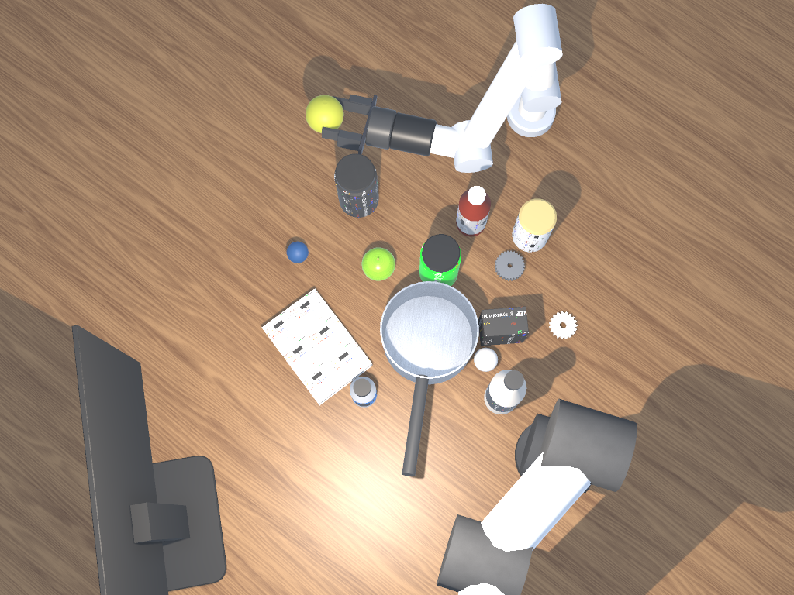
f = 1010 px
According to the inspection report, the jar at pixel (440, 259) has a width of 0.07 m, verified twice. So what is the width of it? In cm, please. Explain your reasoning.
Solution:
Actual span ~ 7.0 cm, as given
No estimate is needed, so the answer is 7.0 cm.
